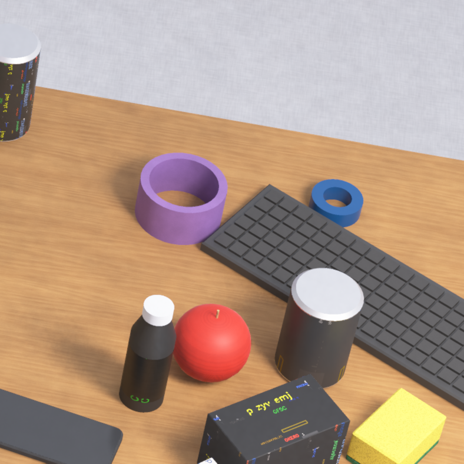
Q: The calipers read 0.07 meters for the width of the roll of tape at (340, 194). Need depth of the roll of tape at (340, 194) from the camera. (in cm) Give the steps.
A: Physical span ≈ 7.0 cm (your figure)
Endpoints: (314, 186), (359, 213)
Span in the image = √((359 − 314)² + (213 − 186)²) = 52 px
Focal length ≈ 2720 px
Distance = focal length × physical span ÷ span in the image = 2720 × 7.0 ÷ 52 = 366.2 cm
